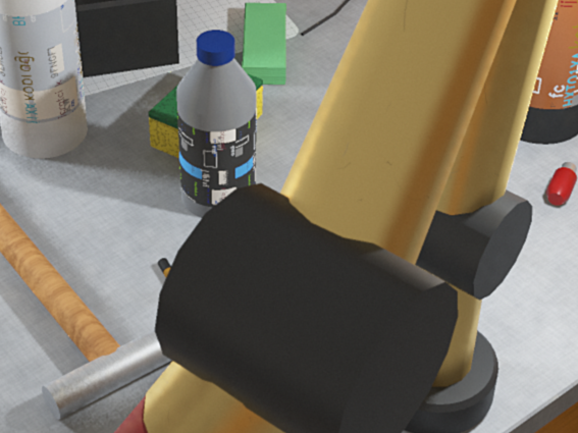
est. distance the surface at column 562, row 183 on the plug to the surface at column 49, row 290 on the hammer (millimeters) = 433
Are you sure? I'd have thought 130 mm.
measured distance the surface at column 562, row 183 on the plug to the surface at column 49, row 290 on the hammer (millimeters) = 433
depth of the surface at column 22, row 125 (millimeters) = 1154
